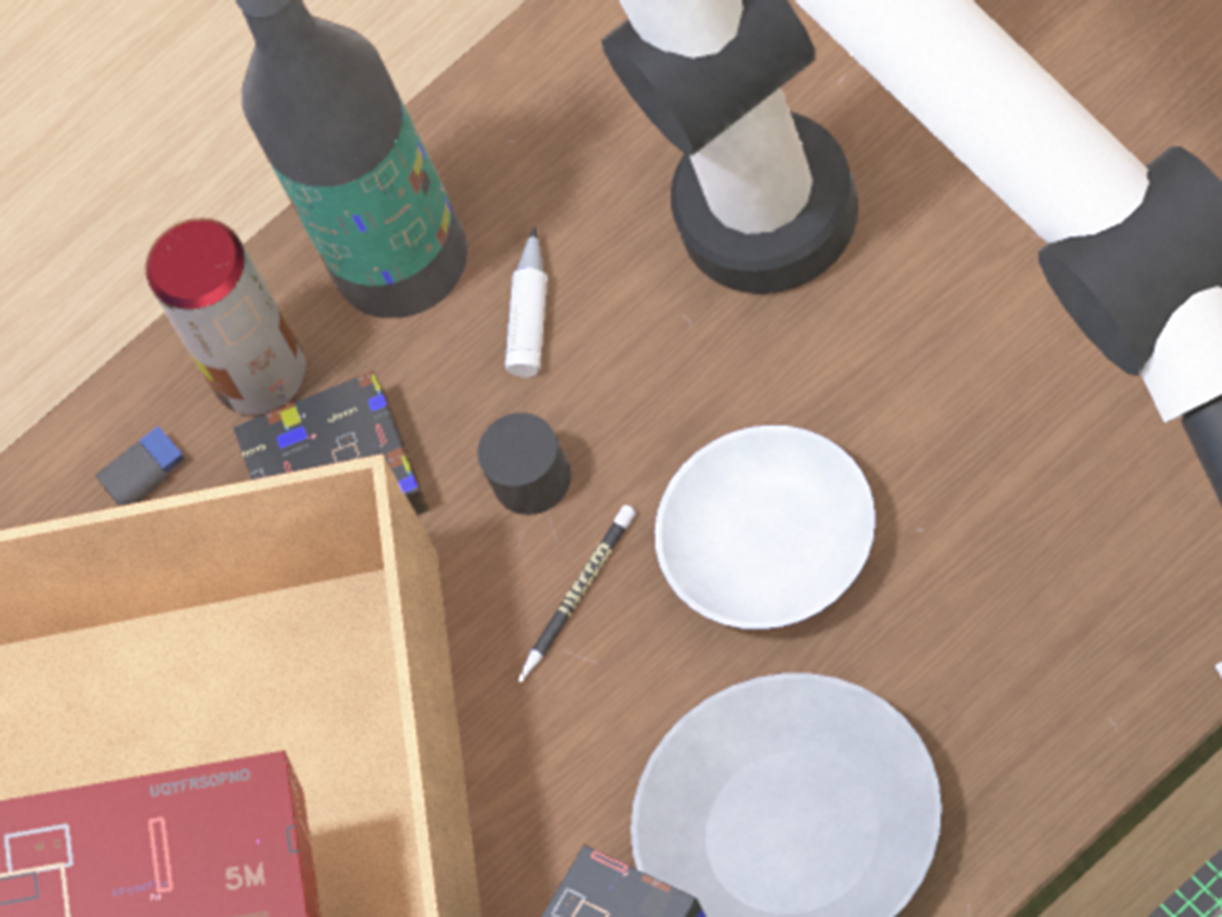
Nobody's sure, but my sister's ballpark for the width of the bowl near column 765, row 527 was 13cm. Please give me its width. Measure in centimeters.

11cm

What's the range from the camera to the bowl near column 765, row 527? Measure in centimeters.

280cm

